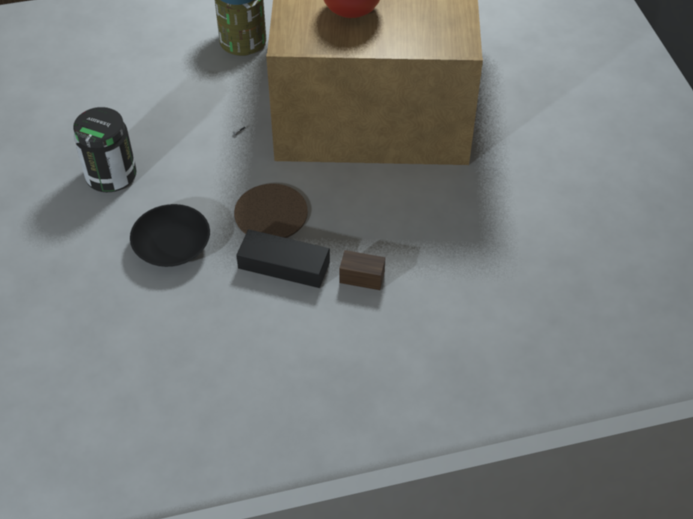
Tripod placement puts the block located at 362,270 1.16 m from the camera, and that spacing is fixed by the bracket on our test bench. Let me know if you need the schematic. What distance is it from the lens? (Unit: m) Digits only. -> 1.16
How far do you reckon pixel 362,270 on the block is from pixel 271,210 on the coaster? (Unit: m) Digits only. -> 0.15
